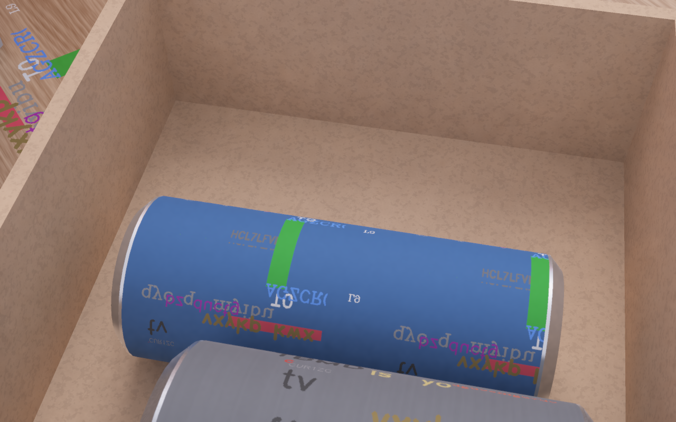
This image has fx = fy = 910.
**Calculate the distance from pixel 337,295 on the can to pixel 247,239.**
33 mm

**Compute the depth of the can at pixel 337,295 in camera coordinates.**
266 mm

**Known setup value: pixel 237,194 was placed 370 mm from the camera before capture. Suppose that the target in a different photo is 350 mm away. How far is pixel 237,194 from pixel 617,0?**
223 mm

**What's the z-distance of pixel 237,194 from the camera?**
370 mm

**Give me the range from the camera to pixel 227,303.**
279 mm

